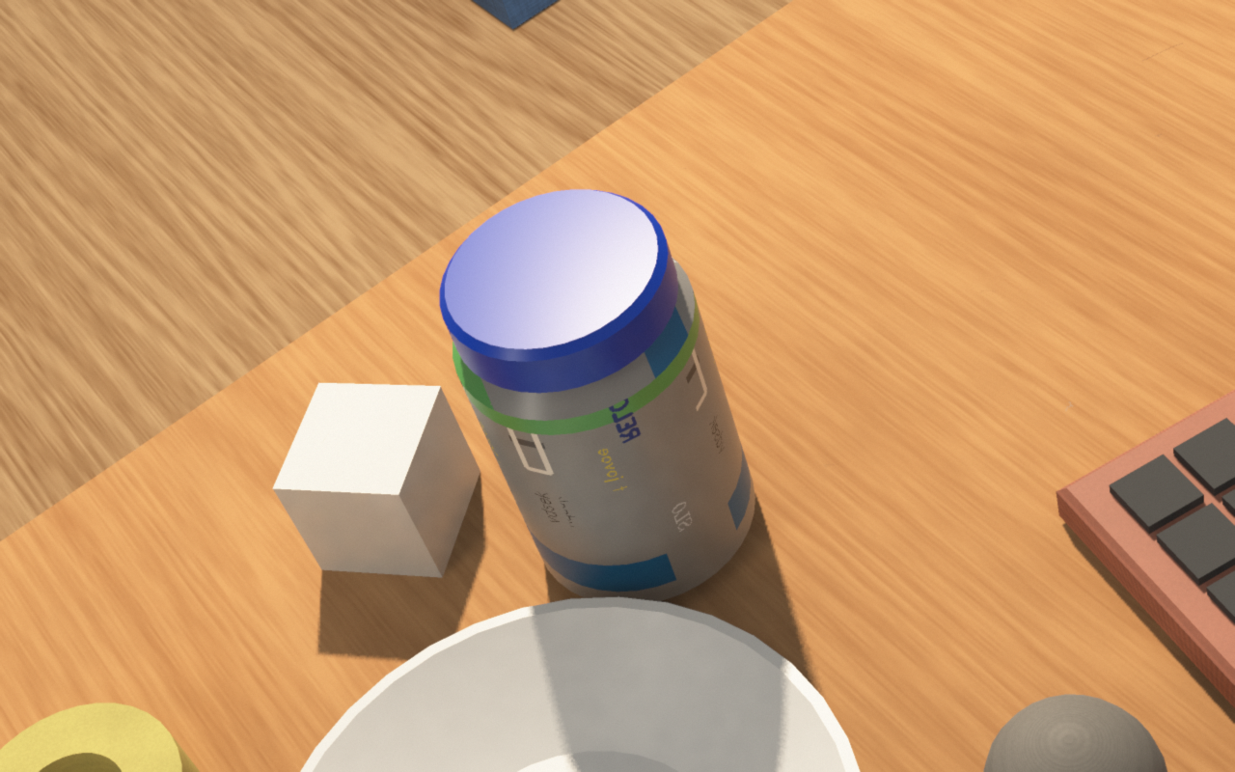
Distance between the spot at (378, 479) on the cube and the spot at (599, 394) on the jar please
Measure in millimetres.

90 millimeters

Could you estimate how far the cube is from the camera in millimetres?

516 millimeters

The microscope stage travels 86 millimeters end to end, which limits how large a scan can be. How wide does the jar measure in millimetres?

58 millimeters

